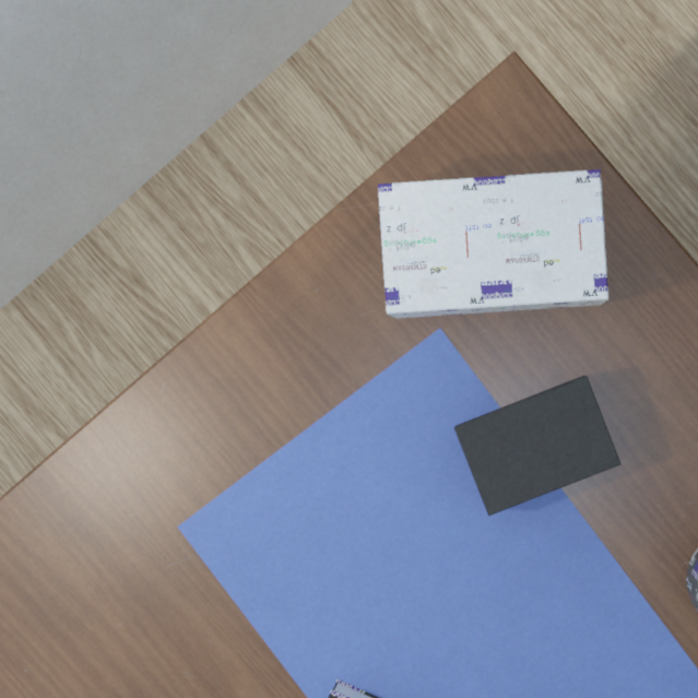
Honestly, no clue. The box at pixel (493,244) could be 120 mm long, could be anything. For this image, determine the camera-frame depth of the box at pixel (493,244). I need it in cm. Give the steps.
Physical span ≈ 12.4 cm
Opposite edges: (382, 251), (604, 237)
Apparent span = √((604 − 382)² + (251 − 237)²) = 222 px
Focal length ≈ 1500 px
Distance = focal length × physical span / apparent span = 1500 × 12.4 / 222 = 83.8 cm
